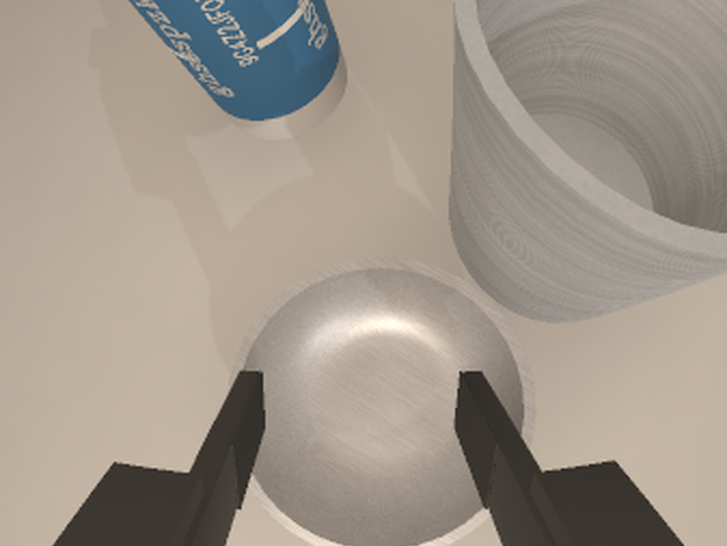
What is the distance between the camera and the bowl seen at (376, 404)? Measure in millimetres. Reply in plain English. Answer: Its depth is about 135 mm.
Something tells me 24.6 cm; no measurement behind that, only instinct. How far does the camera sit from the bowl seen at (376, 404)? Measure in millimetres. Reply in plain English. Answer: 135 mm.
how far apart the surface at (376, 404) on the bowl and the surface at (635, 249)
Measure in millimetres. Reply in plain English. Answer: Roughly 96 mm in a straight line.
